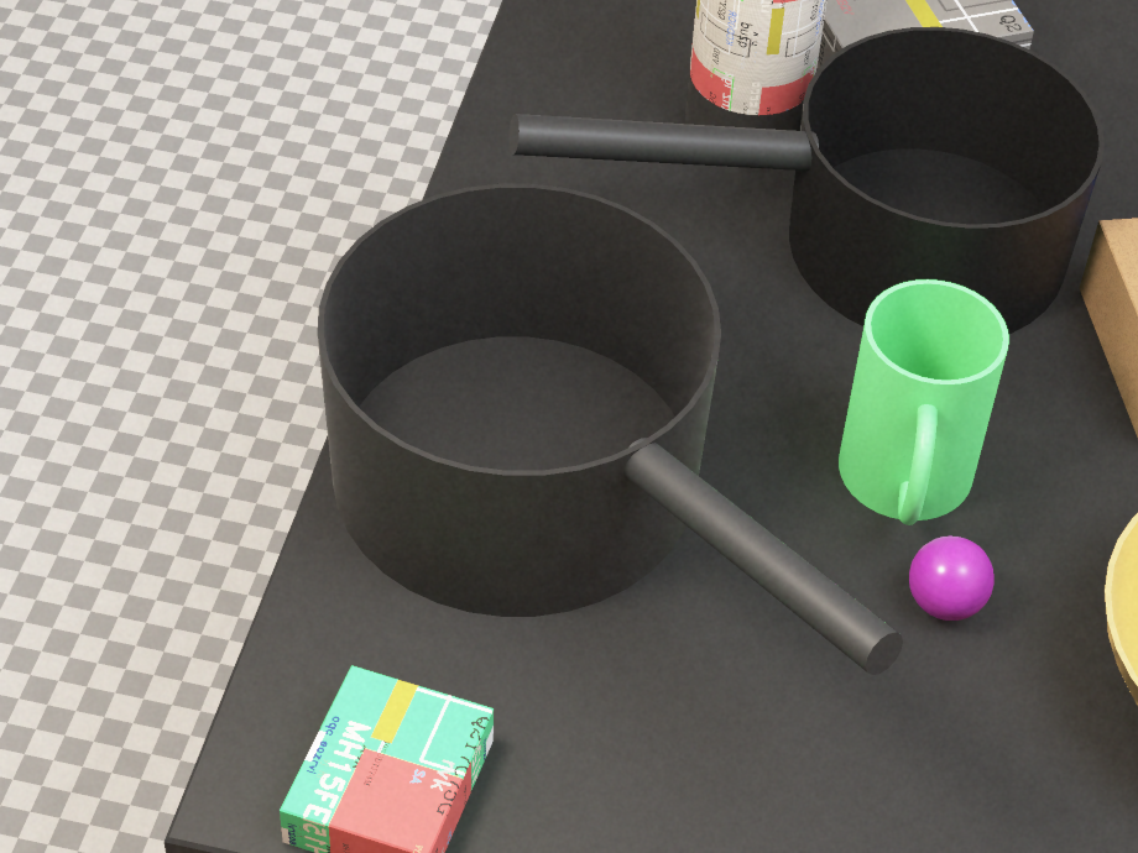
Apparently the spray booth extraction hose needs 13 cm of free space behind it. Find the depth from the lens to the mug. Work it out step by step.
Actual size ≈ 7.1 cm
Edge pixels: (853, 384), (988, 418)
Size in the image = √((988 - 853)² + (418 - 384)²) = 139 px
Focal length ≈ 2290 px
Depth = focal length × actual size / size in the image = 2290 × 7.1 / 139 = 117.0 cm
